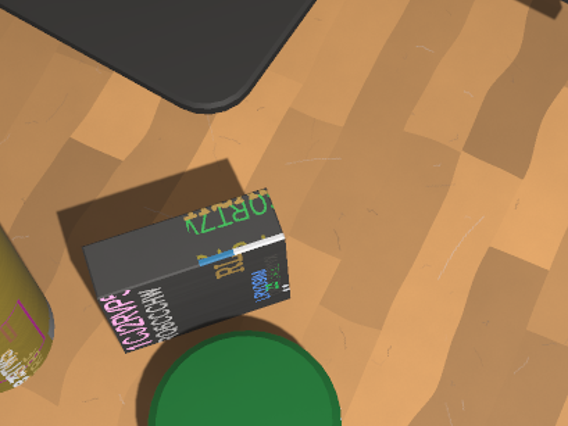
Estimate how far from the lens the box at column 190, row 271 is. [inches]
~20.4 in
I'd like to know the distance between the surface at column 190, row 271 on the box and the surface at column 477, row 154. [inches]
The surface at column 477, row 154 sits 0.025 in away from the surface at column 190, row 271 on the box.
Roughly 7 in. The 0.025 in figure must have the wrong number or unit.
